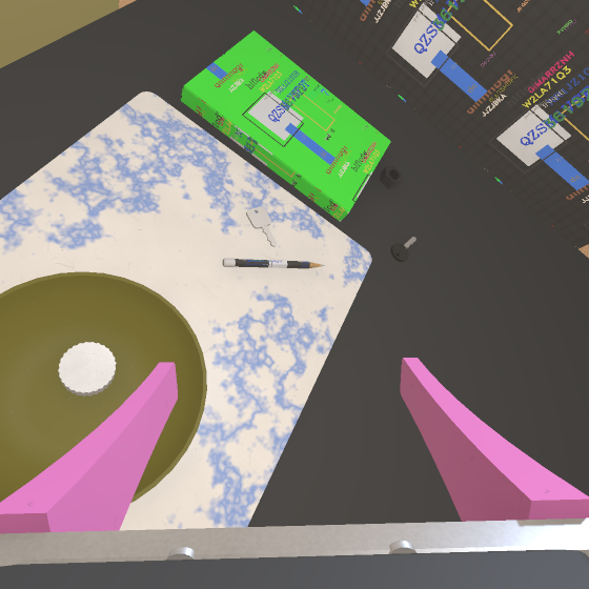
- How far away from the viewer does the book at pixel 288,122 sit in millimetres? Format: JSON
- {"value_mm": 479}
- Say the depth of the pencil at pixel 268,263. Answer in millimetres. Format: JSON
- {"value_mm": 407}
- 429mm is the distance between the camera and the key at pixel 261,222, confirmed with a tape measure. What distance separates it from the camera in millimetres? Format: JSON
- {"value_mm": 429}
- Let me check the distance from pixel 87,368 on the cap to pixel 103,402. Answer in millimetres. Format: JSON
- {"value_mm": 30}
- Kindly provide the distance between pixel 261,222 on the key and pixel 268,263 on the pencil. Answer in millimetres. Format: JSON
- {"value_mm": 51}
